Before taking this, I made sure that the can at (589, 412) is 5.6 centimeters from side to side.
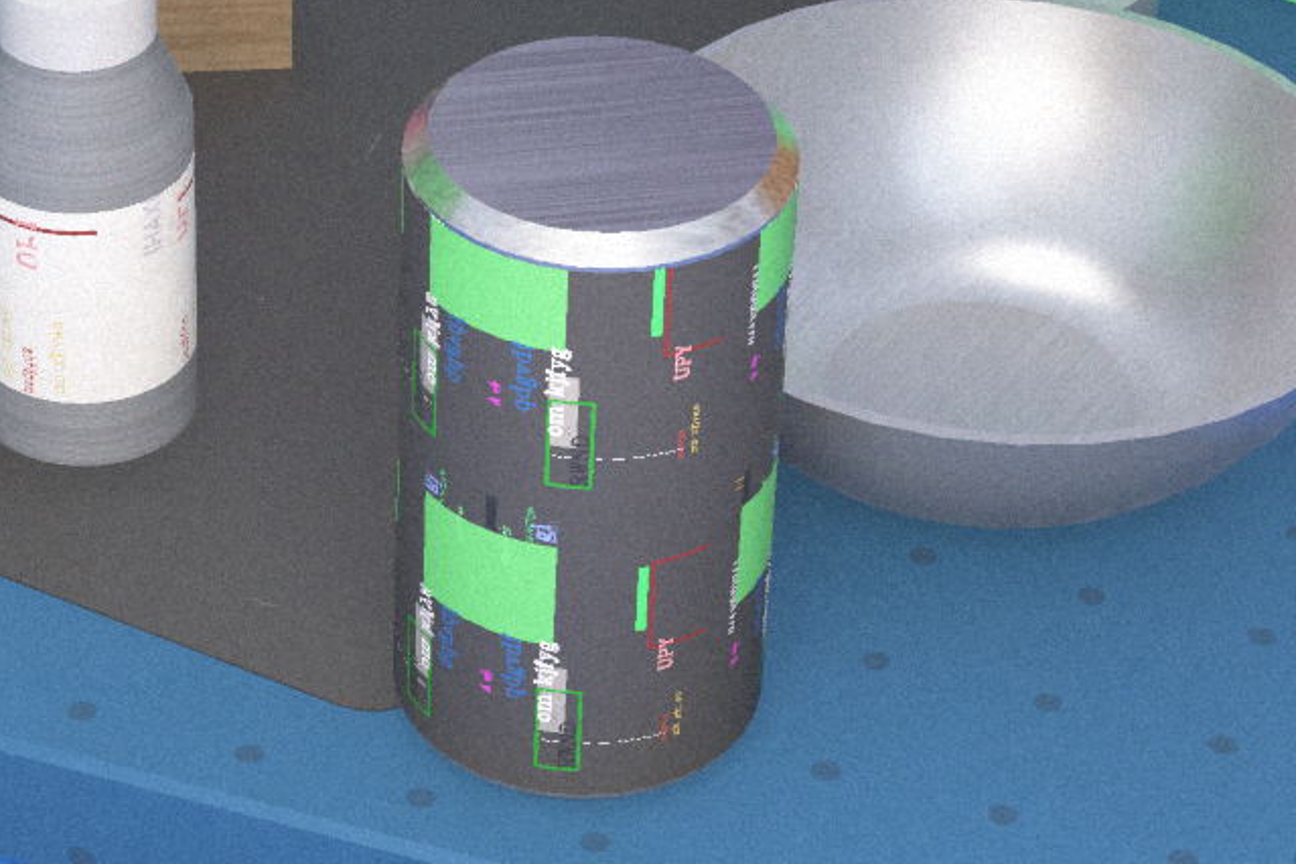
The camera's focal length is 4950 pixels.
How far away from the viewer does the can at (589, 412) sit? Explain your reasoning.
Real span = 5.6 cm, as given
Edges: (399, 415), (780, 421)
Span in the image = √((780 - 399)² + (421 - 415)²) = 381 px
Depth = focal length × real span / span in the image = 4950 × 5.6 / 381 = 72.8 cm
